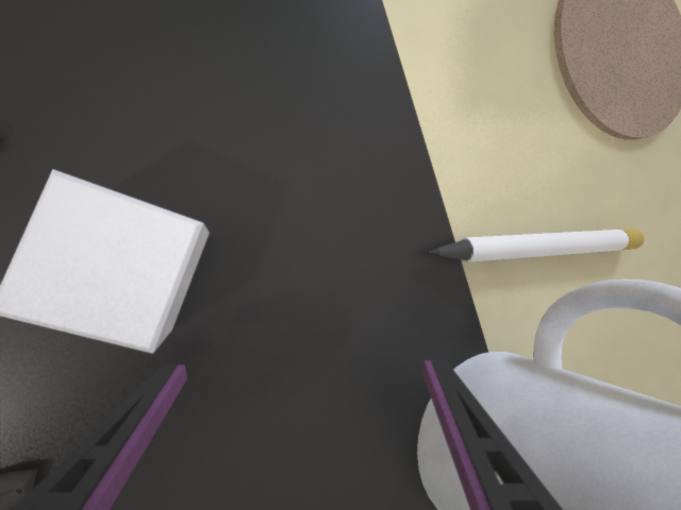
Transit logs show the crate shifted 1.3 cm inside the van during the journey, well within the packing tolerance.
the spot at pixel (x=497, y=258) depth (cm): 16
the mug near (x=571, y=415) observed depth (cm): 11
